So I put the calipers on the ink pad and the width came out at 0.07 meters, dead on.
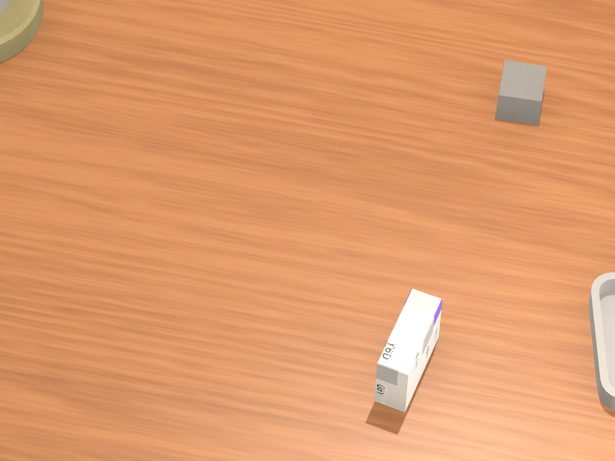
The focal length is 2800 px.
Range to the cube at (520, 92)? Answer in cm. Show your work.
Physical span: about 4.0 cm
Edges: (499, 89), (542, 95)
Span in the image = sqrt((542 - 499)^2 + (95 - 89)^2) = 43 px
Depth = focal length * physical span / span in the image = 2800 * 4.0 / 43 = 260.5 cm
